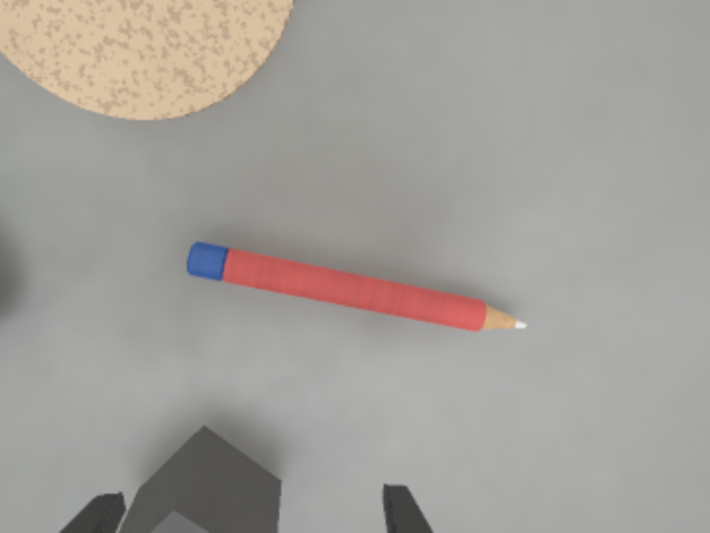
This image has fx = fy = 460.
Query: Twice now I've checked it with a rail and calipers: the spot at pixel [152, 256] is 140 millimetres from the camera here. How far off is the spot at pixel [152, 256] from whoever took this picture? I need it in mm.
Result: 140 millimetres
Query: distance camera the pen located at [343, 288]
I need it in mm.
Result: about 138 millimetres
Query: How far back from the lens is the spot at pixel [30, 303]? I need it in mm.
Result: about 141 millimetres
